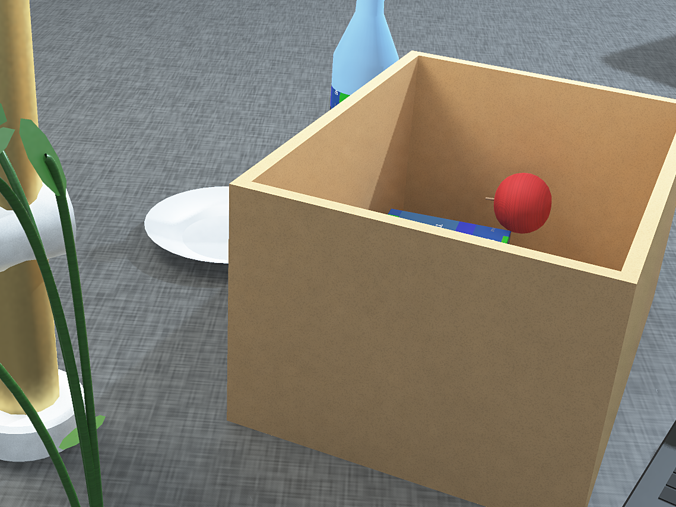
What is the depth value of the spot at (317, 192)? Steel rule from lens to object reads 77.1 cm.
77.1 cm
